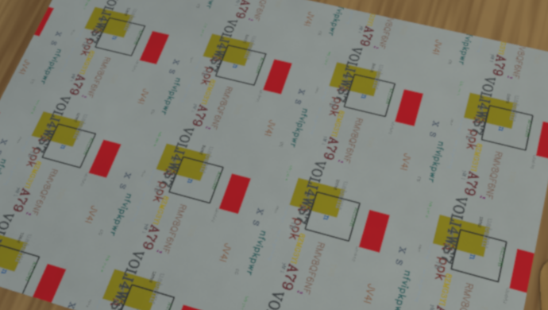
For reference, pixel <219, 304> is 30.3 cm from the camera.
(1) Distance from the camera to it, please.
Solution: 30.3 cm
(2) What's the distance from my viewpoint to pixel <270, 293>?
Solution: ~30.4 cm
